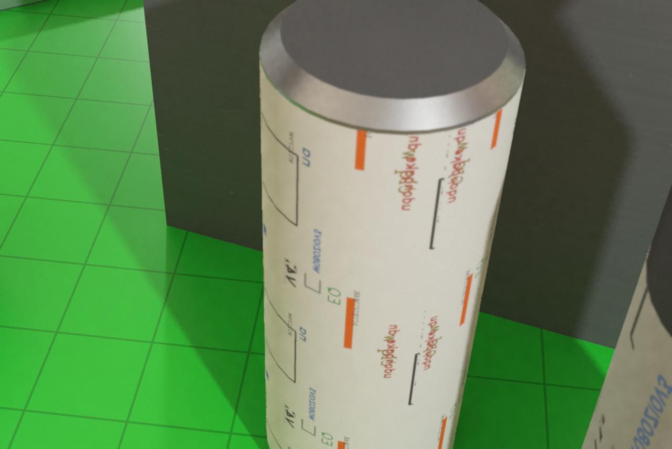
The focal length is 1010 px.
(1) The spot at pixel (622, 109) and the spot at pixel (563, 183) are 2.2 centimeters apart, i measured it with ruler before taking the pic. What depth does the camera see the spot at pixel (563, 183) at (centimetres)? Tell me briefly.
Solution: Depth: 20.6 centimeters.
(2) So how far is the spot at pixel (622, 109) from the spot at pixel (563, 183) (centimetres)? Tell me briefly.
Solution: The answer is 2.2 centimeters.
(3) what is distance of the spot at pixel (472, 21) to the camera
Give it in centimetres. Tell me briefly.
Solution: 14.8 centimeters.
